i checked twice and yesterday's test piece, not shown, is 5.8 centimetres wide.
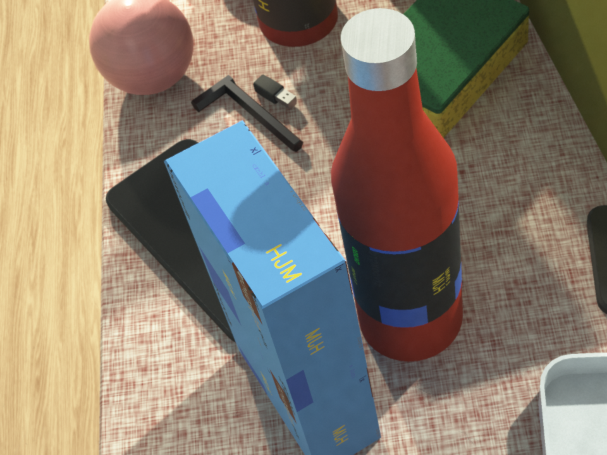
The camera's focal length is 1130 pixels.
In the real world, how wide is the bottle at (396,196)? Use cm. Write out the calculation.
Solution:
Distance from the camera ≈ 52.5 cm
Endpoints: (334, 196), (456, 173)
Size in pixels = √((456 − 334)² + (196 − 173)²) = 124 px
Physical size = distance from the camera × size in pixels ÷ focal length = 52.5 × 124 ÷ 1130 = 5.8 cm
